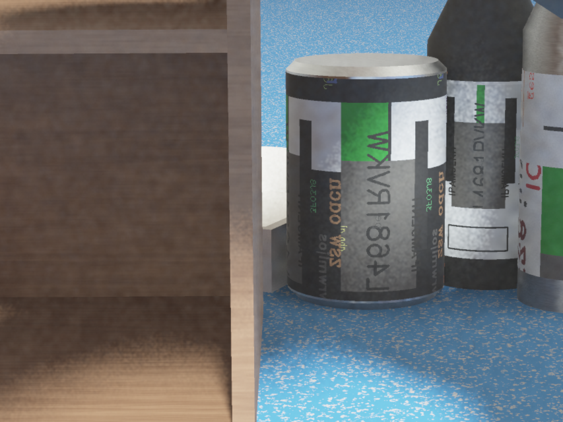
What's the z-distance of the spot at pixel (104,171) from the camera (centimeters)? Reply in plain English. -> The spot at pixel (104,171) is at a depth of 68.5 cm.
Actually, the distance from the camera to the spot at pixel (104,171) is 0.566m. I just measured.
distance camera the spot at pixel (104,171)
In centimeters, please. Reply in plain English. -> The spot at pixel (104,171) is at a depth of 56.6 cm.
